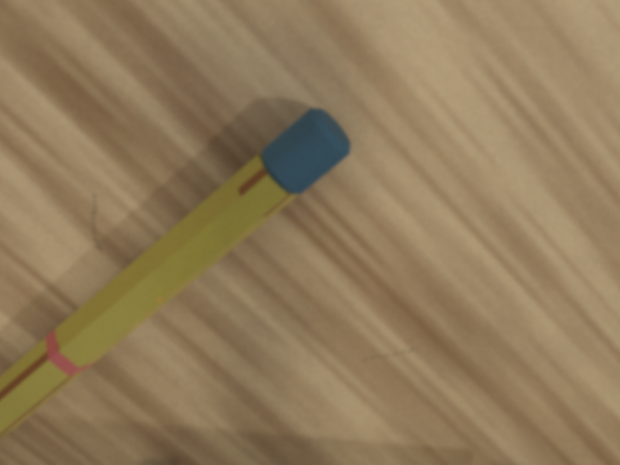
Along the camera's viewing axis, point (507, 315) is 14.1 cm out.
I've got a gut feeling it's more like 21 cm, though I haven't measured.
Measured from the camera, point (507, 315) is 14.1 cm away.
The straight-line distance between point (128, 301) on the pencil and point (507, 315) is 6.6 cm.
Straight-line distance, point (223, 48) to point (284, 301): 4.6 cm.
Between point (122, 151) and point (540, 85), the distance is 6.7 cm.
